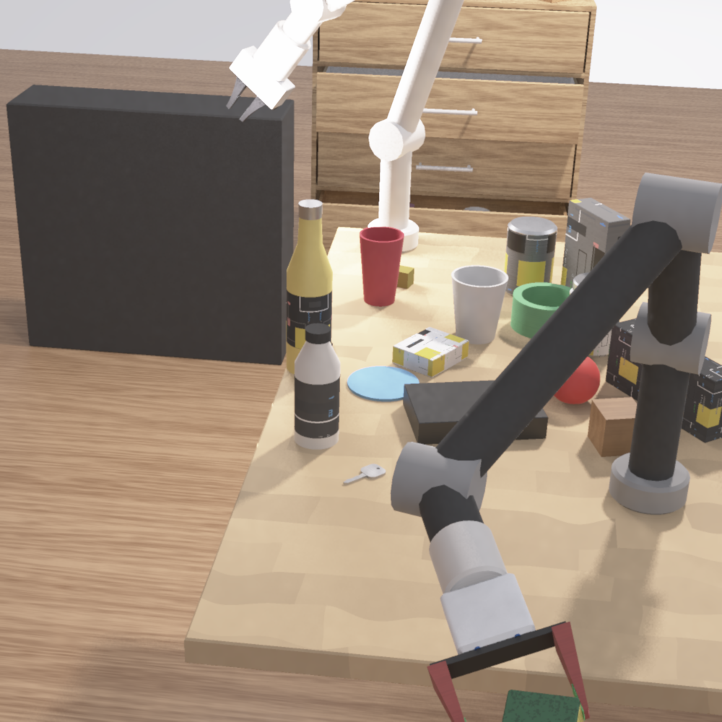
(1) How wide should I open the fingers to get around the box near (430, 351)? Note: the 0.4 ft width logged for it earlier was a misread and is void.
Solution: roughly 0.3 ft
